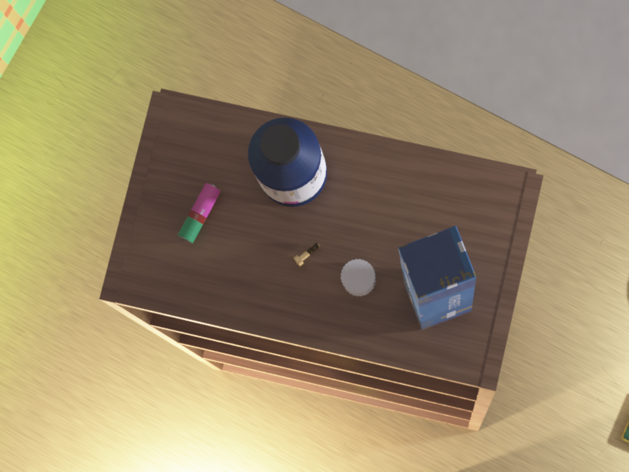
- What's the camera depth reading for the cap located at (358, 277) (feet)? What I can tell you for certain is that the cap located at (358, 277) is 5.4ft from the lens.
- 5.4ft.
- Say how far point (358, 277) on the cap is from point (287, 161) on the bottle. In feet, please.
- 0.5ft.
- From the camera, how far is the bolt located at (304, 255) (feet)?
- 5.5ft.
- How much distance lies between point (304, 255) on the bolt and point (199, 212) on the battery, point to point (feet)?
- 0.4ft.
